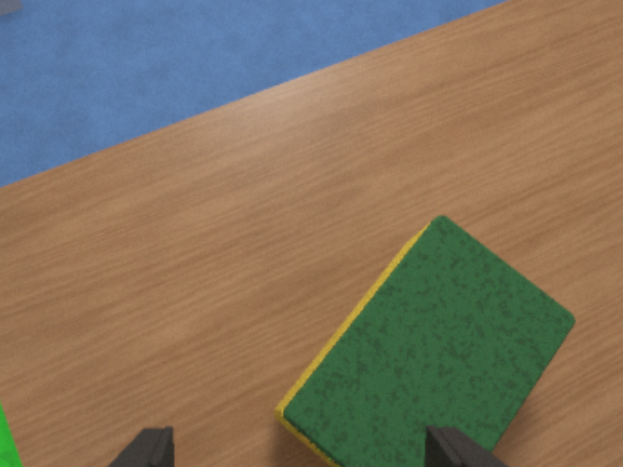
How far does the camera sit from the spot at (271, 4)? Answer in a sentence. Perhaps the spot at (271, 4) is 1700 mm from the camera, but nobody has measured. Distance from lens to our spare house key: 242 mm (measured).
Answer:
The depth is 1364 mm.
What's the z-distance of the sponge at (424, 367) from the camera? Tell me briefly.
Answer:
Depth: 173 mm.
